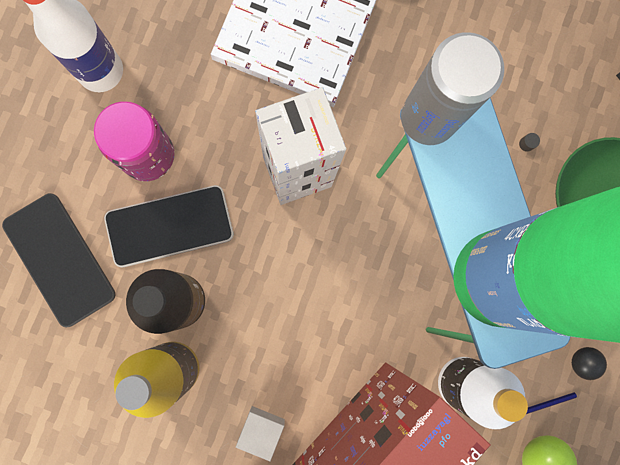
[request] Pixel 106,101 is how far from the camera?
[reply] 82.1cm
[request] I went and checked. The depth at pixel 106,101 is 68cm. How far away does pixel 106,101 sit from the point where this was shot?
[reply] 68cm
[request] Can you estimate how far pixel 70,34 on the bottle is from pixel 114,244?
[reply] 21.1cm
